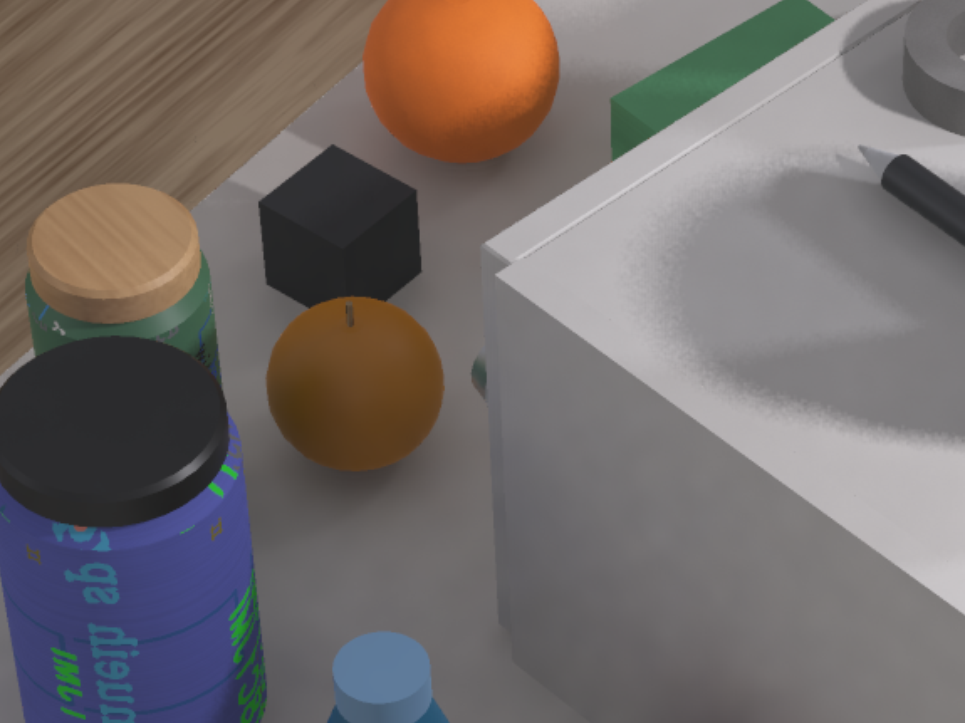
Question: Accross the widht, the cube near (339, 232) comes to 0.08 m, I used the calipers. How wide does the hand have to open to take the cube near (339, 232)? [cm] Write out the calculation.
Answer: Real size ~ 8.0 cm, as given
So the width is 8.0 cm.
